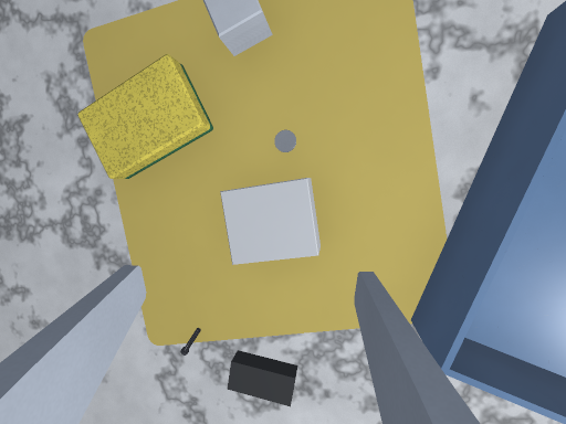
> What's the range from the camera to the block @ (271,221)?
Relative to the camera, the block @ (271,221) sits at a depth of 23.6 cm.
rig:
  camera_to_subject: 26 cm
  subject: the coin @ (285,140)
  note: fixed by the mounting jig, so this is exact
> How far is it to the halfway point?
It works out to 13 cm.
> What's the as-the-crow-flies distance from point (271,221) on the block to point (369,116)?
As the crow flies, point (271,221) on the block to point (369,116) is 12.1 cm.
